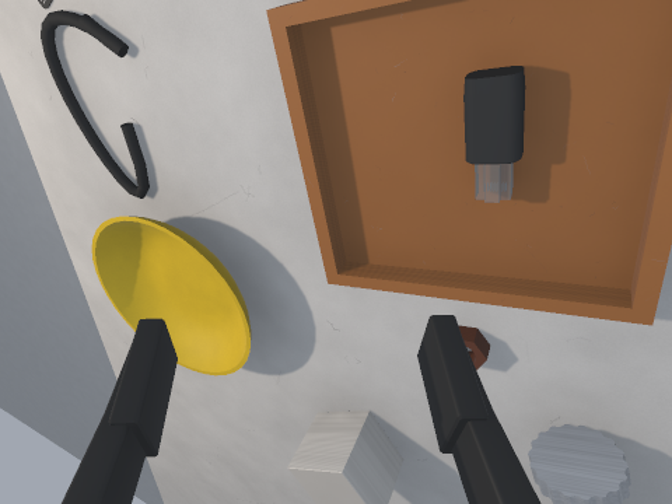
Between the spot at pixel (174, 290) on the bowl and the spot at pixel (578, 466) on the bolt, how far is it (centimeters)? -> approximately 24.9 cm
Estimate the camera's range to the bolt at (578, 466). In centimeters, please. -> approximately 20.9 cm
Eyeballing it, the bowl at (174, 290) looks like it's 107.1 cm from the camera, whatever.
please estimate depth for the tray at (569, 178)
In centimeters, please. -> approximately 16.3 cm
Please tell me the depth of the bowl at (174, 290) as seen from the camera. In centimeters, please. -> approximately 30.3 cm
